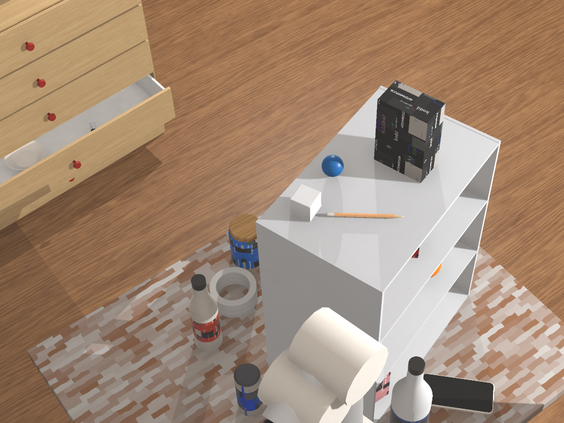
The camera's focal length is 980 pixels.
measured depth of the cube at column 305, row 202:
6 ft
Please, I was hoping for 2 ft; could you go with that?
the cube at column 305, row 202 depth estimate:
6 ft
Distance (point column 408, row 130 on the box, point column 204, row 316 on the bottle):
2 ft
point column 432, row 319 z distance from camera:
7 ft
